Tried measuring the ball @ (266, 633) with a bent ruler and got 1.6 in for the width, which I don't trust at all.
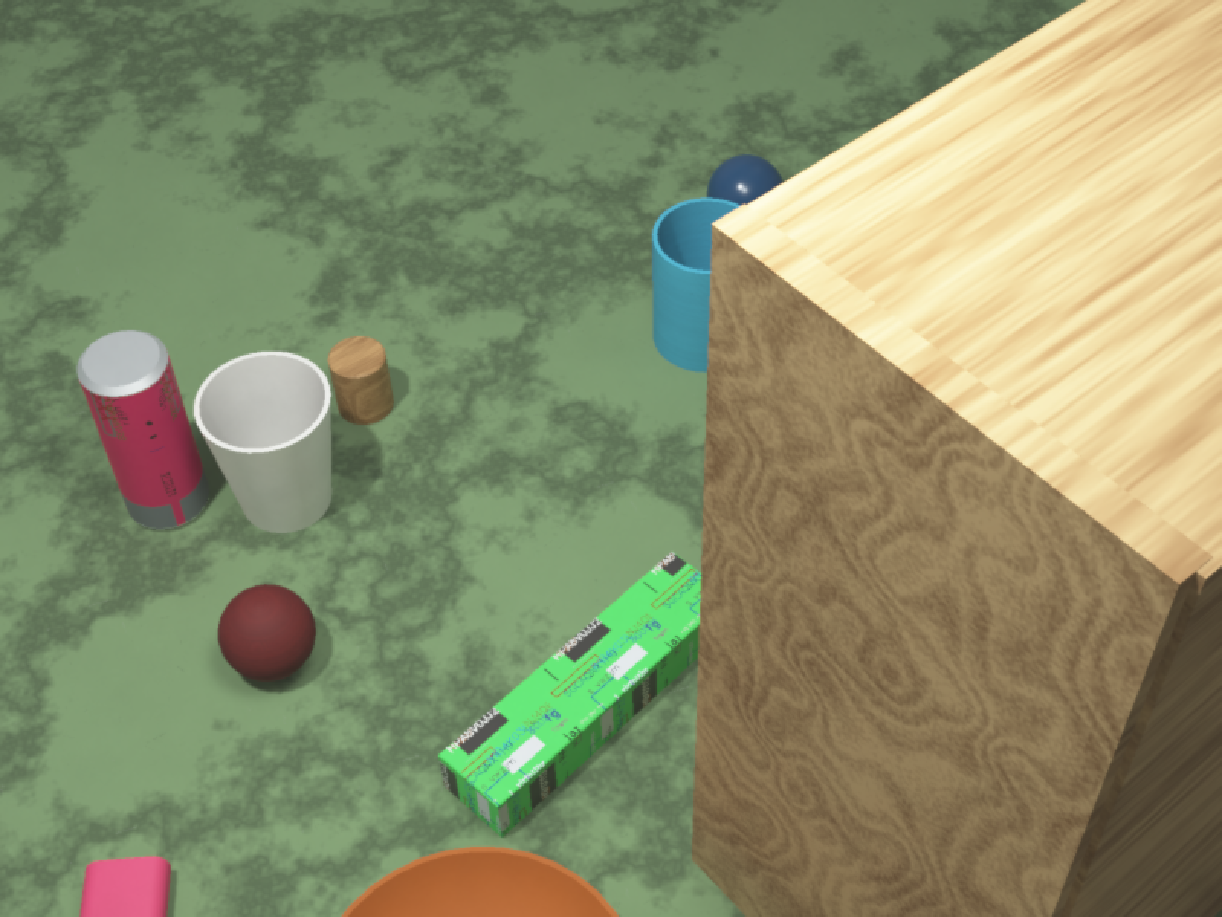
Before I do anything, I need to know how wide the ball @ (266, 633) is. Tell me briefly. For the ball @ (266, 633), the width is 2.2 in.
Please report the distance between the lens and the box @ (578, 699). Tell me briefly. The depth of the box @ (578, 699) is 39.4 in.
